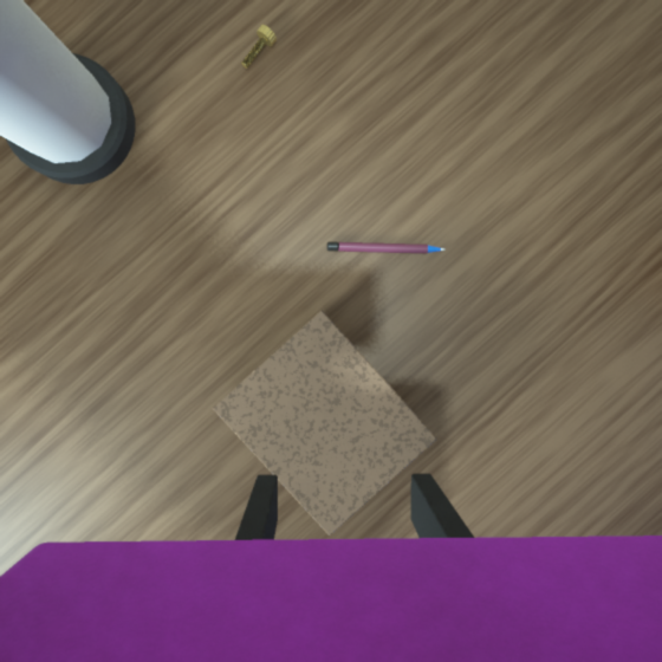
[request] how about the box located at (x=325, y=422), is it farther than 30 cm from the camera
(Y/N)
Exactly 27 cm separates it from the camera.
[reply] N
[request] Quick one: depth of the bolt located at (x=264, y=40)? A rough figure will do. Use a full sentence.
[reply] The bolt located at (x=264, y=40) is at a depth of 32 cm.
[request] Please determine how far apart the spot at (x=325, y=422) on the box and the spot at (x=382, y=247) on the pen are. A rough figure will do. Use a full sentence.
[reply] The direct distance between the spot at (x=325, y=422) on the box and the spot at (x=382, y=247) on the pen works out to 12 cm.
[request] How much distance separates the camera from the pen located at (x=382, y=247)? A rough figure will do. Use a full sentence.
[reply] The pen located at (x=382, y=247) is at a depth of 32 cm.
